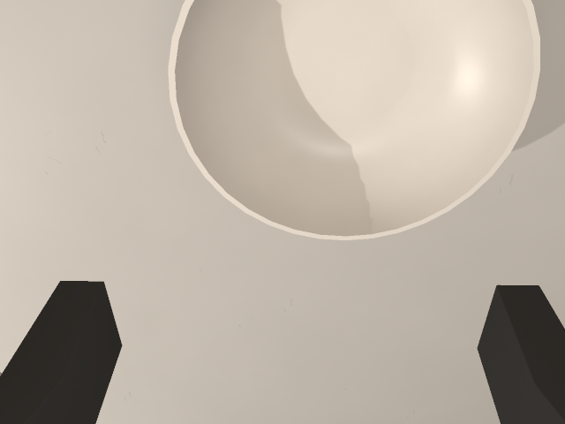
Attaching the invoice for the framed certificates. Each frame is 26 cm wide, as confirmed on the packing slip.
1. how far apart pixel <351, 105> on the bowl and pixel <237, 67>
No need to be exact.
Taking depth into account, pixel <351, 105> on the bowl and pixel <237, 67> are 6 cm apart.
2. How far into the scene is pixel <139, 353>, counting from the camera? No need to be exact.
The scene depth at pixel <139, 353> is 43 cm.
